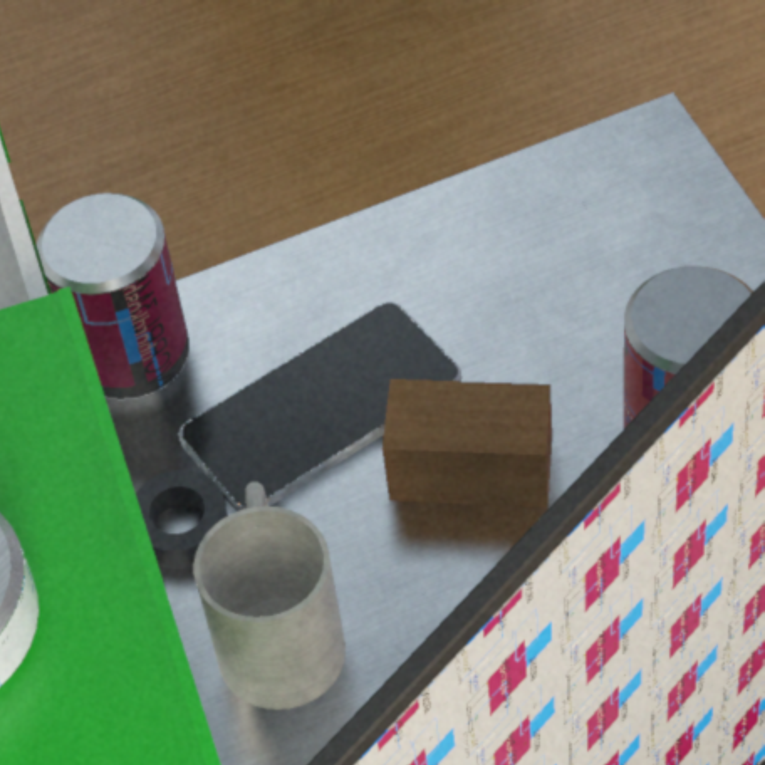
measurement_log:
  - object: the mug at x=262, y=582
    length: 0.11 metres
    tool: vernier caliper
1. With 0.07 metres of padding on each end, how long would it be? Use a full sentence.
Going by the figure you gave, it's 0.25 metres.
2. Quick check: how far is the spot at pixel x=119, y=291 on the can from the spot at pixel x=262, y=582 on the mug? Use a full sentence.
The vector from the spot at pixel x=119, y=291 on the can to the spot at pixel x=262, y=582 on the mug has a length of 0.18 metres.
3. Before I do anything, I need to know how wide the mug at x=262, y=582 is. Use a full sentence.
The true width of the mug at x=262, y=582 is 0.07 metres.
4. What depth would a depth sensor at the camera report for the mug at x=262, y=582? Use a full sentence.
The depth at the mug at x=262, y=582 is 1.23 metres.
